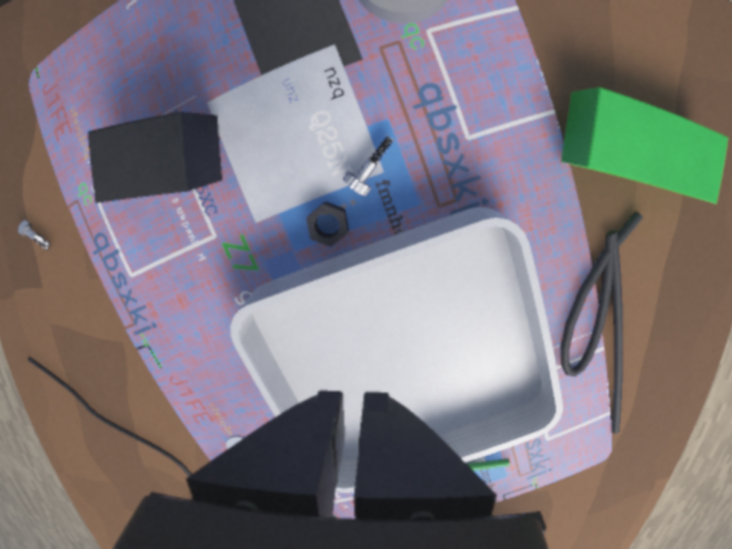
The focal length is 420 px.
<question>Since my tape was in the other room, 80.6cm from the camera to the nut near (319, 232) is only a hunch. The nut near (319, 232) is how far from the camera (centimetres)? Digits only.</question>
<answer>21.1</answer>
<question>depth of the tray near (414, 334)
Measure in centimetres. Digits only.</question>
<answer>23.1</answer>
